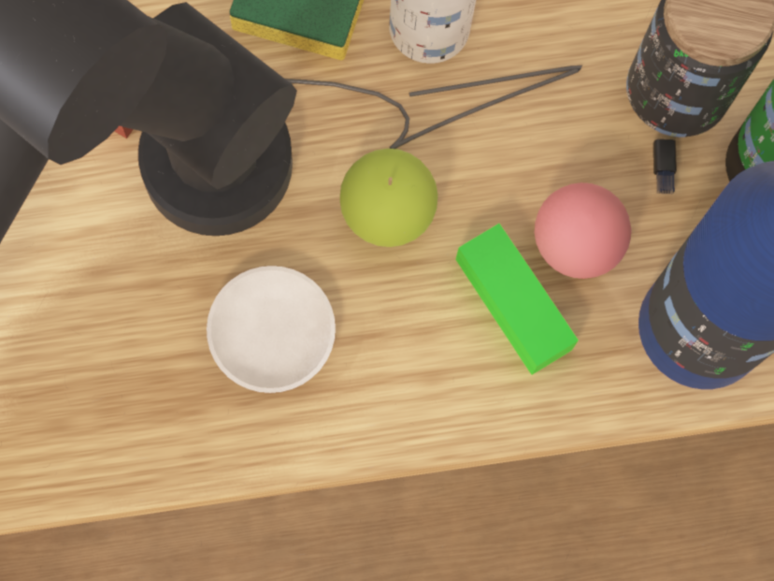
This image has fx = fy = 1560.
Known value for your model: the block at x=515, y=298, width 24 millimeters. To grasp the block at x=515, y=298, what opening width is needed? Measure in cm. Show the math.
Real size = 2.4 cm (from the question)
Answer: 2.4 cm
